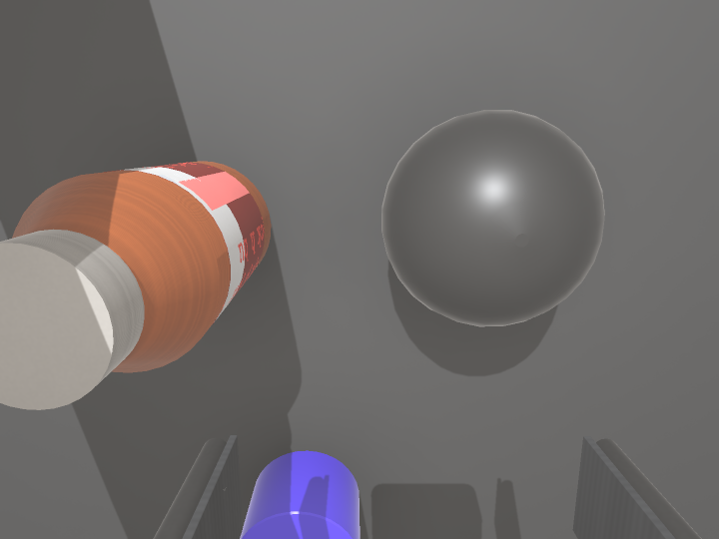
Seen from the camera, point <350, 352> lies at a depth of 203 mm.
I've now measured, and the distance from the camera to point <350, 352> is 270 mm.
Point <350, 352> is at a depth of 270 mm.
